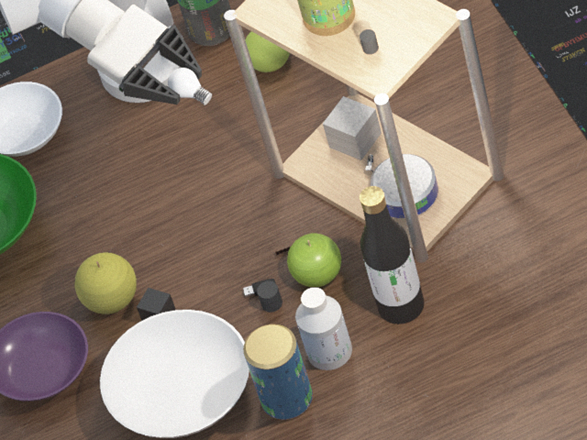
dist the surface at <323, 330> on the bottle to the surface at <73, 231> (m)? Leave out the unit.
0.44

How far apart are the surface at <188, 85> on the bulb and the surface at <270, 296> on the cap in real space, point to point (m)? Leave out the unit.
0.35

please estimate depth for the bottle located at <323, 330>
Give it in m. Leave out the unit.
3.83

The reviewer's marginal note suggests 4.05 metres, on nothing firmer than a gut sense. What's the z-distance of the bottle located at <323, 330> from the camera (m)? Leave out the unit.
3.83

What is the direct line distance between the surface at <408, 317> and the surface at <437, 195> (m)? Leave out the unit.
0.19

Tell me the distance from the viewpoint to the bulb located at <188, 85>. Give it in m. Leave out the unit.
3.73

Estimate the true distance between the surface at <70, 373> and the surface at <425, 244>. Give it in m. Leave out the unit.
0.48

